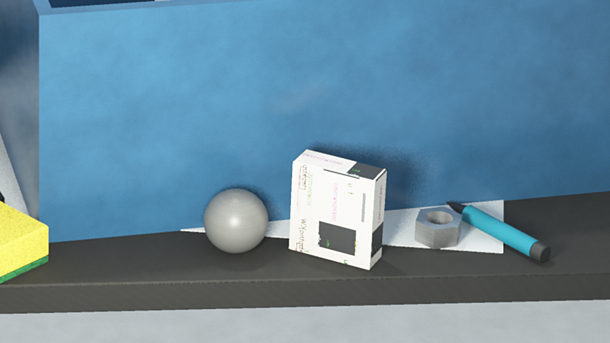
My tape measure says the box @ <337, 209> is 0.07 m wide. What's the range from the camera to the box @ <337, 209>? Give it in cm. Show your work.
True size = 7.0 cm (given)
Endpoints: (291, 206), (383, 212)
Apparent size = √((383 - 291)² + (212 - 206)²) = 92 px
Focal length ≈ 2720 px
Distance from the camera = focal length · true size / apparent size = 2720 · 7.0 / 92 = 207.0 cm
